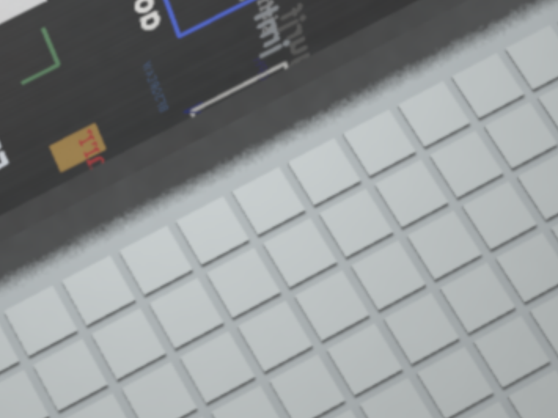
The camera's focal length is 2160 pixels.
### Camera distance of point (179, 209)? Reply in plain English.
That's 0.64 metres.

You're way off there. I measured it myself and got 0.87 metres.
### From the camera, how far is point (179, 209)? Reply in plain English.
The camera is 0.87 metres from point (179, 209).

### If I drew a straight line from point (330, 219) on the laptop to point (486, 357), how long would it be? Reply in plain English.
It comes to 0.08 metres.

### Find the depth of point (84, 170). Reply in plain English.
0.86 metres.

